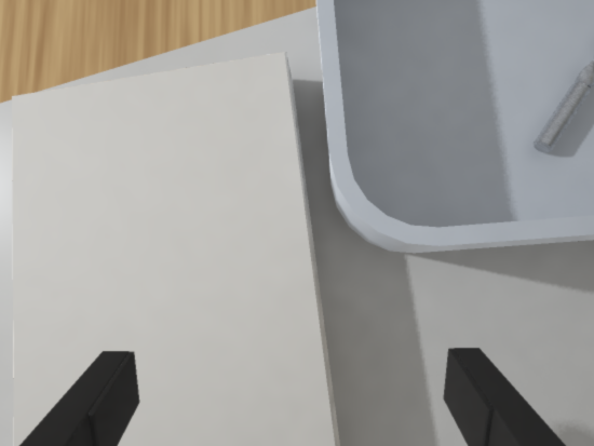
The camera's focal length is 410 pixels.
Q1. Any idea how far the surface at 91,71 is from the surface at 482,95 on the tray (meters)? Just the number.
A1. 0.197

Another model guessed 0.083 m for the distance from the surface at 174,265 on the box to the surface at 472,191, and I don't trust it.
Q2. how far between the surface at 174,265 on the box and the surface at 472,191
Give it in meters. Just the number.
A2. 0.133

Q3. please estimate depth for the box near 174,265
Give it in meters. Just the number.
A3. 0.166

